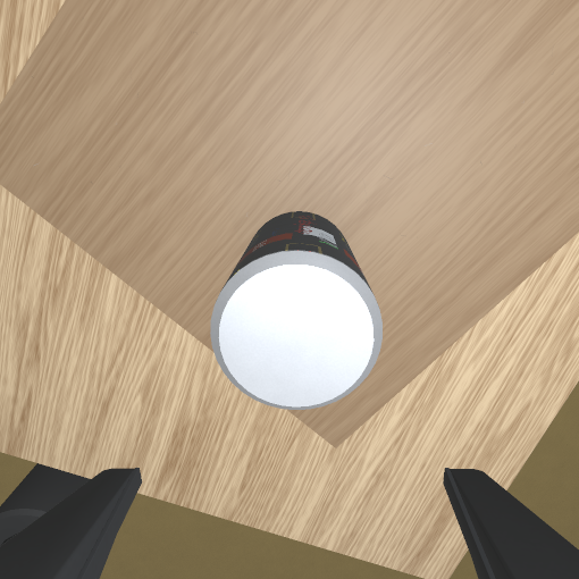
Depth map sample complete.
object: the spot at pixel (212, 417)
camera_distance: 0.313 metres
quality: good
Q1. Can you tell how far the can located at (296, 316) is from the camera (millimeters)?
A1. 157 mm.

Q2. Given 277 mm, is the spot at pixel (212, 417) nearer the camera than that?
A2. Nope.

